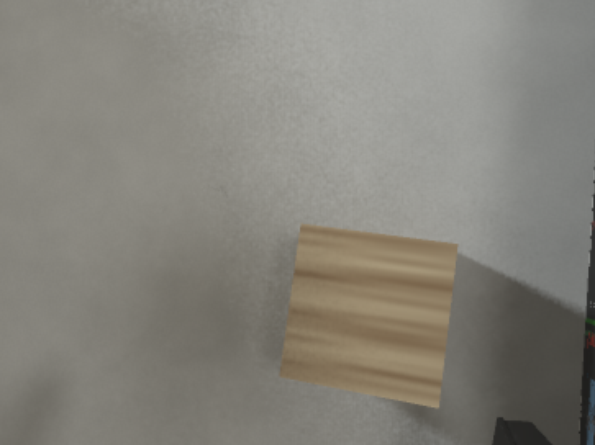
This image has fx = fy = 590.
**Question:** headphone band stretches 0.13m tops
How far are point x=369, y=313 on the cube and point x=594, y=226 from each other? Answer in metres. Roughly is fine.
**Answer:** 0.07

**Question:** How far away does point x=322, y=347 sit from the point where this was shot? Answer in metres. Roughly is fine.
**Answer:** 0.15

